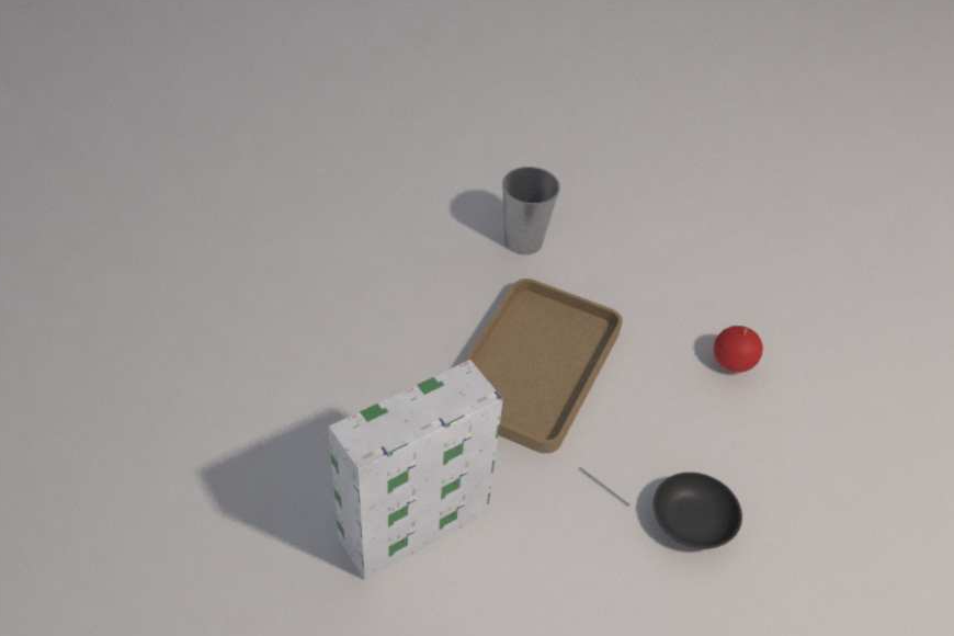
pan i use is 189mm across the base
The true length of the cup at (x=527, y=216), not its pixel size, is 120mm.
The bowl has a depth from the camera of 1136mm.
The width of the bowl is 96mm.
